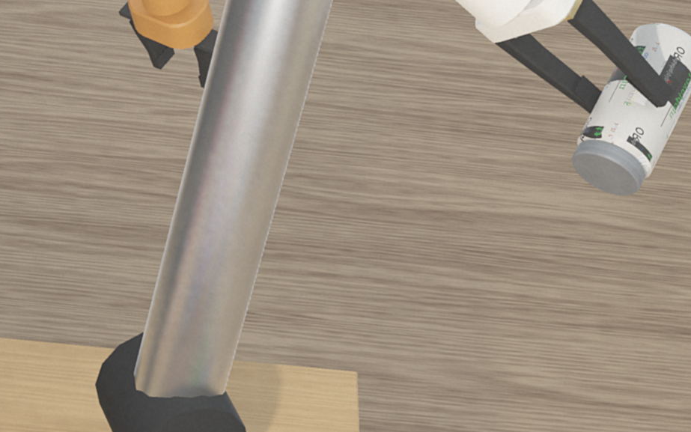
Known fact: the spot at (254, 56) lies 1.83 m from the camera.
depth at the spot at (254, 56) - 1.83 m
